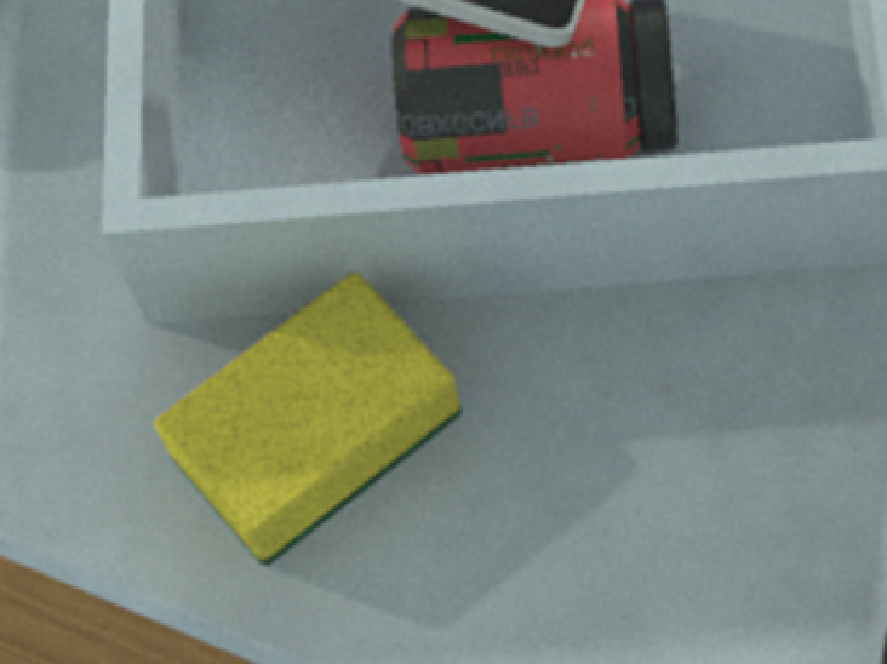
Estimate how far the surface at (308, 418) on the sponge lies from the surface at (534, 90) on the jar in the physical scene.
approx 14.8 cm
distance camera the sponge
It's roughly 89.6 cm from the lens.
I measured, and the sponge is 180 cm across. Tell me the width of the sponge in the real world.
That 180 cm doesn't fit this picture. I'd estimate 6.7 cm.
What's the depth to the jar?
Roughly 92.4 cm.
